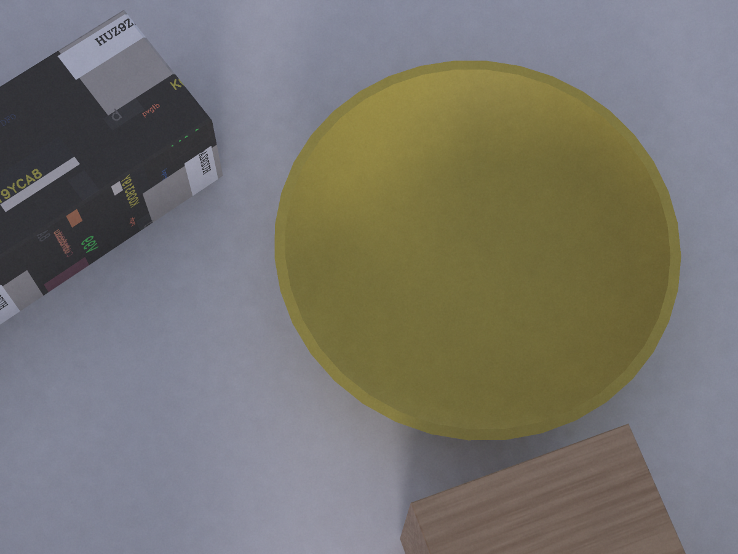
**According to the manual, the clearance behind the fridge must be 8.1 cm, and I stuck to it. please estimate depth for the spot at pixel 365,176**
Close to 39.3 cm.

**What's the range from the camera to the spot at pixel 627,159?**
I'd estimate 38.3 cm.

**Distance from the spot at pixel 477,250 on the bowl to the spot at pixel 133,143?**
10.5 cm or so.

